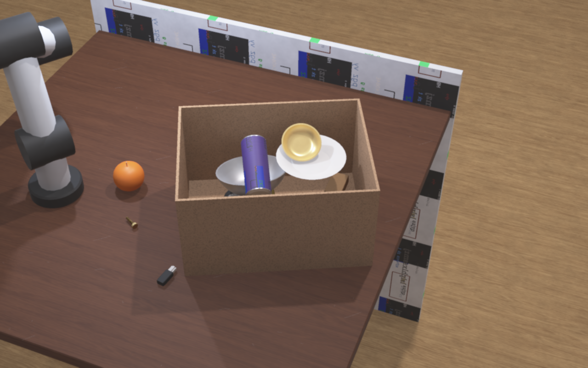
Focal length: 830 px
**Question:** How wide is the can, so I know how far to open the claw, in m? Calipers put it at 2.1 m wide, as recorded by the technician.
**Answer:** About 0.05 m, going by the photo. Is 2.1 m a typo?

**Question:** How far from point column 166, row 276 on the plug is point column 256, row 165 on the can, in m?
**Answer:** ~0.3 m.

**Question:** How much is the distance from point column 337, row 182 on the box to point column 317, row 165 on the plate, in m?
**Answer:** ~0.08 m.

